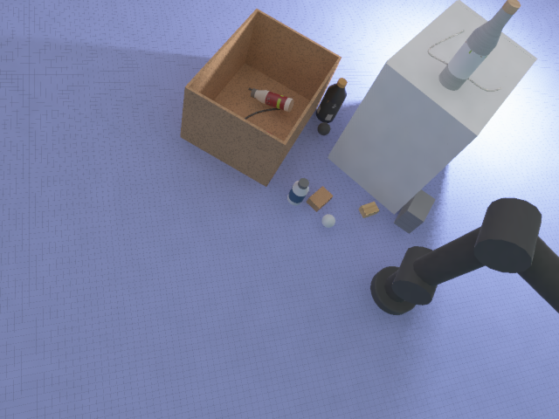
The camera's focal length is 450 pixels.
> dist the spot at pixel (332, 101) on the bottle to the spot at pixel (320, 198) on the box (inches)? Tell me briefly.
~12.8 inches
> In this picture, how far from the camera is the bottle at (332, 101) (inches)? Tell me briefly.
Depth: 55.8 inches.
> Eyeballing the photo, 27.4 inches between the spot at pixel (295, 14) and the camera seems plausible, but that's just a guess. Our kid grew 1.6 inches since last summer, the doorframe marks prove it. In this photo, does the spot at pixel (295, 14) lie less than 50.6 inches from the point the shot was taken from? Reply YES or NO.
NO
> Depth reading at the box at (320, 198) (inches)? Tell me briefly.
Depth: 52.4 inches.
